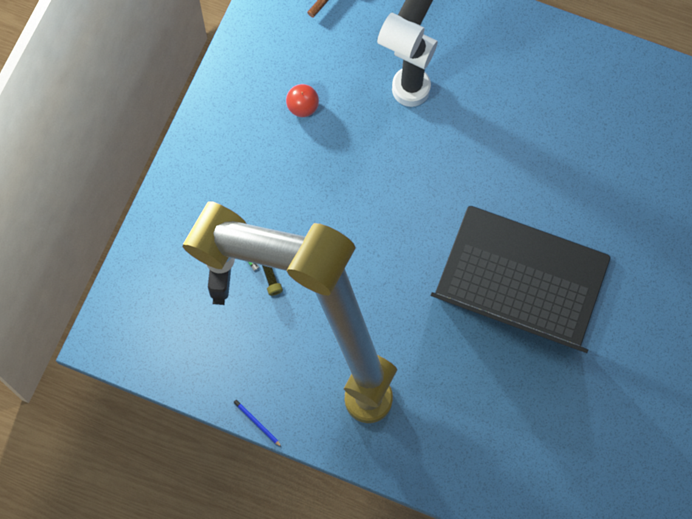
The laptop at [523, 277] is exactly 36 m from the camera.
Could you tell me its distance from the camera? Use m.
About 2.69 m, going by the photo. Is 36 m a typo?
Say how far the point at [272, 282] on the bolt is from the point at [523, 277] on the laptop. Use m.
Roughly 0.51 m
